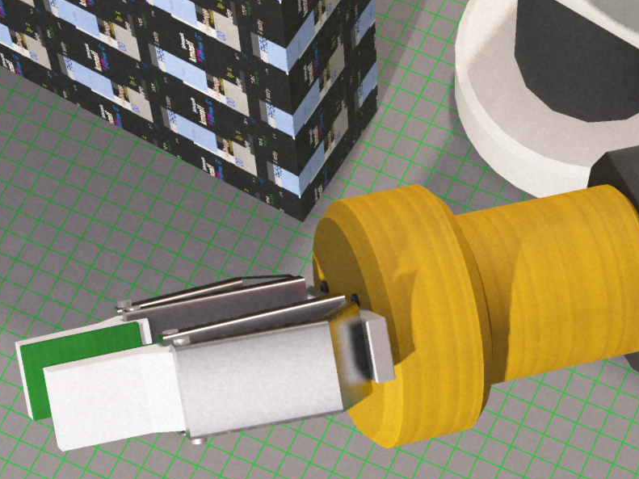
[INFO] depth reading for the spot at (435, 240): 73.5 cm.
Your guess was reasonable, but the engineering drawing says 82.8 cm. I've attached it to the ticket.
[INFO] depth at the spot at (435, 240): 82.8 cm.
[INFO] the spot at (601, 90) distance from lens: 118 cm.
